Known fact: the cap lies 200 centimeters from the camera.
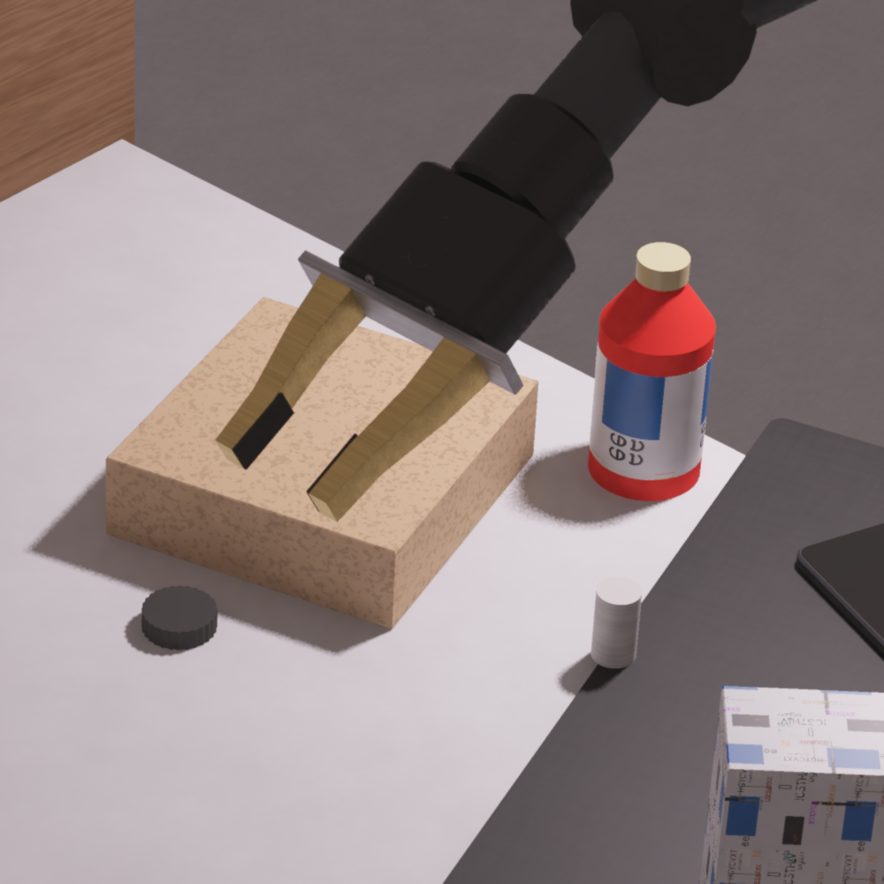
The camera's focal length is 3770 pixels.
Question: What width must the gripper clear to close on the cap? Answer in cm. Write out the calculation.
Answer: Depth = 200.0 cm (from the question)
Edges: (141, 617), (217, 617)
Apparent size = 217 - 141 = 76 px
Actual size = depth × apparent size / focal length = 200.0 × 76 / 3770 = 4.0 cm
